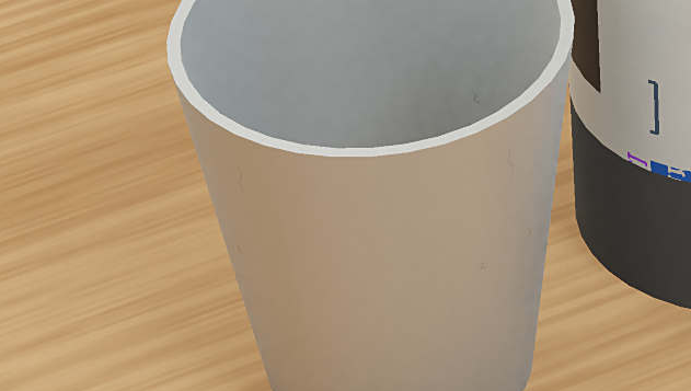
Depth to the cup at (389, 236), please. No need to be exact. The camera is 30 in from the cup at (389, 236).
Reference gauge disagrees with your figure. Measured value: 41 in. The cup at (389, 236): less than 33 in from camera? No.
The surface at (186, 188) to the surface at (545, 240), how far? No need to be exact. I get 7 in.
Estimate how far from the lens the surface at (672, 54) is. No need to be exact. The depth is 43 in.
